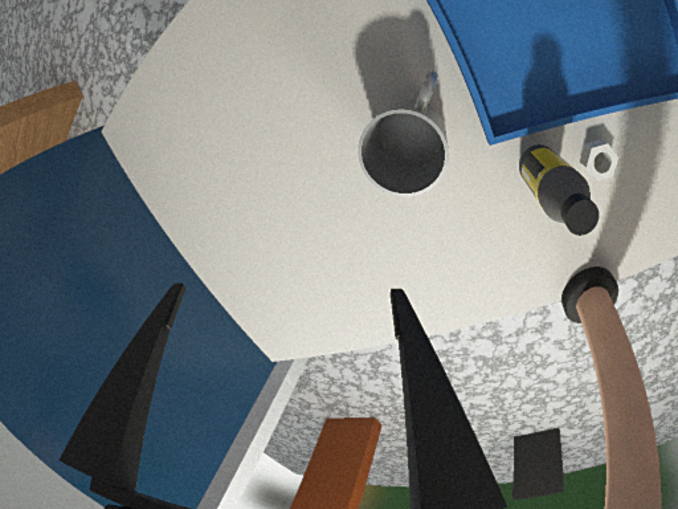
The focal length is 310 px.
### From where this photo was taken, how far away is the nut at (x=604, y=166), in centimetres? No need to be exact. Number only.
24

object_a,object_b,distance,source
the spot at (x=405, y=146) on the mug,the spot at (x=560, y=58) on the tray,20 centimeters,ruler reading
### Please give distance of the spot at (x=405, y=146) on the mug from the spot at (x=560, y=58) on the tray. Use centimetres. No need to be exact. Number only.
20

